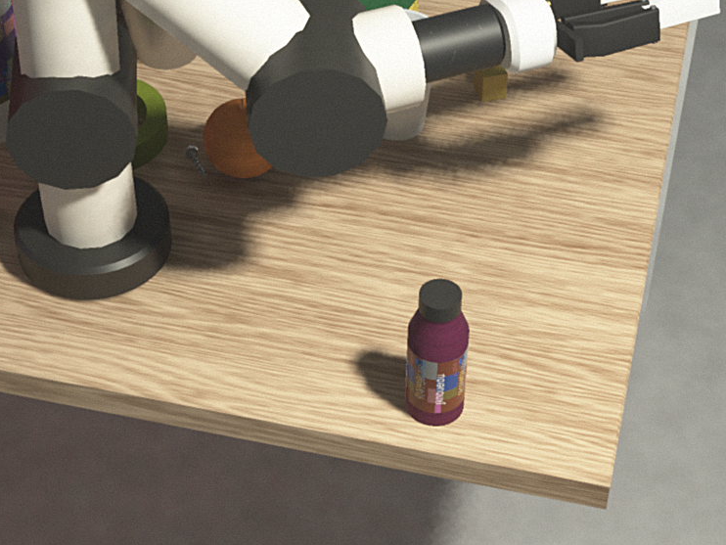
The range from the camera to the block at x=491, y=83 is 1.452 meters.
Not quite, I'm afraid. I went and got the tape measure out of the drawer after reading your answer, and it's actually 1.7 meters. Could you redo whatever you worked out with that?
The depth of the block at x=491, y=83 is 1.7 meters.
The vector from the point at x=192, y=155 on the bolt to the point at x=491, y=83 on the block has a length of 0.319 meters.
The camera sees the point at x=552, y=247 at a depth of 1.561 meters.
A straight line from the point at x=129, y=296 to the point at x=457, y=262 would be 0.307 meters long.
